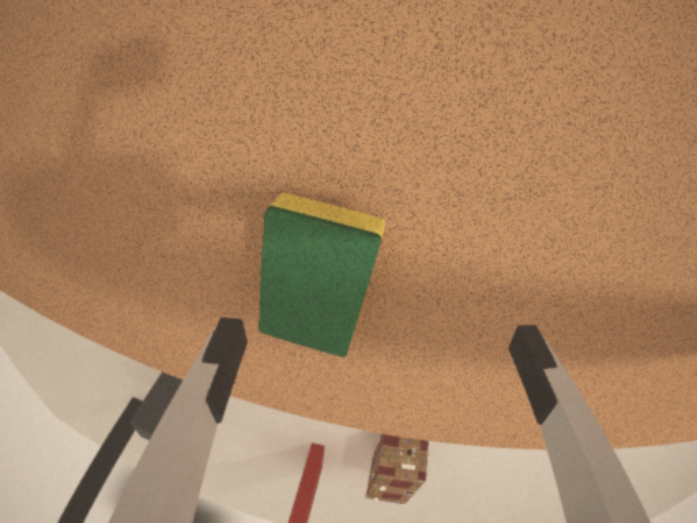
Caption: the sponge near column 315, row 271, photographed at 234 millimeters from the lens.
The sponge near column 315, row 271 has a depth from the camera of 234 millimeters.
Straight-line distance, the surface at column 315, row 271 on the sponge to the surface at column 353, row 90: 121 millimeters.
